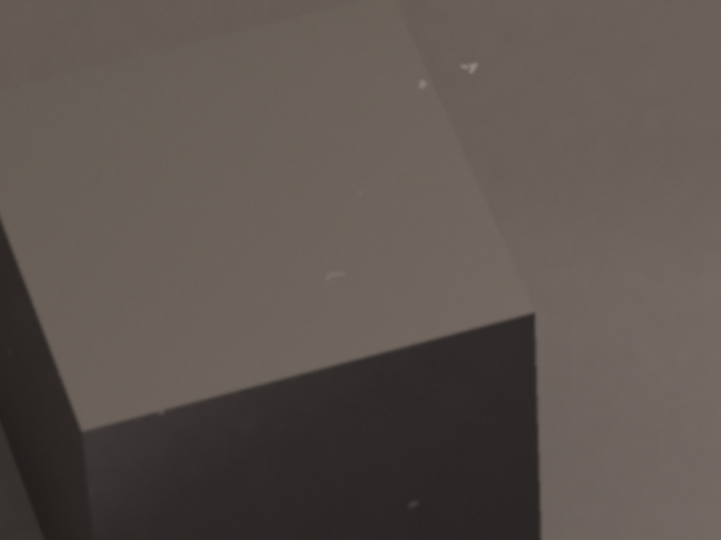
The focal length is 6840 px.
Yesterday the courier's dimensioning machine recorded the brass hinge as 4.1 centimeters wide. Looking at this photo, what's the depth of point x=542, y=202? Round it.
62 centimeters

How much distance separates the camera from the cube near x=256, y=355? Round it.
56 centimeters

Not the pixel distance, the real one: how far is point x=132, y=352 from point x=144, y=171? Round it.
2 centimeters

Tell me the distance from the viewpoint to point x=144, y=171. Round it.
58 centimeters

